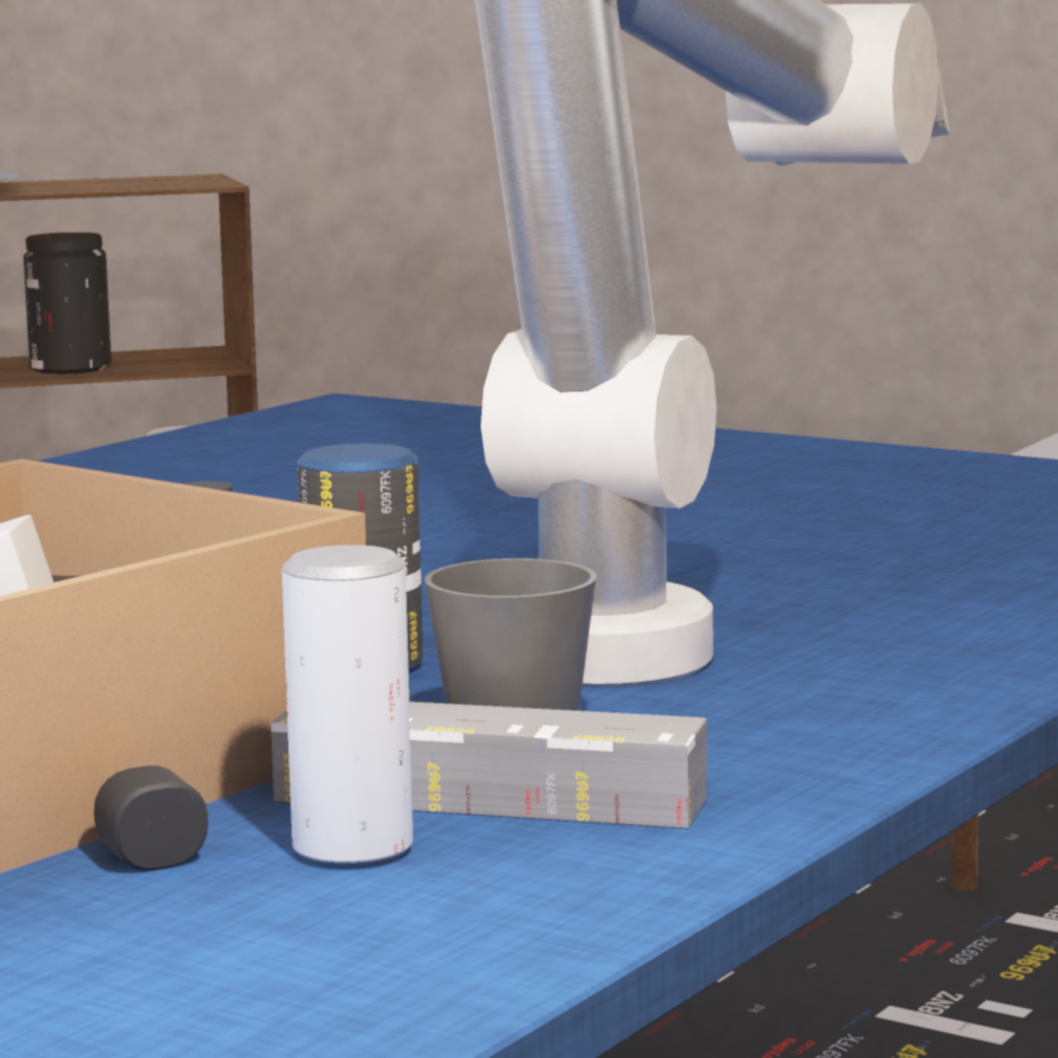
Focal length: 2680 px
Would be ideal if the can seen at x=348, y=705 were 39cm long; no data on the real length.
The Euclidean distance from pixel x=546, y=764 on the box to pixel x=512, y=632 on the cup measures 8cm.
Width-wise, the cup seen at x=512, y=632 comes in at 8cm.
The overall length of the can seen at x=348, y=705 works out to 14cm.
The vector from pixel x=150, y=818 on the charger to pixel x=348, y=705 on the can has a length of 10cm.
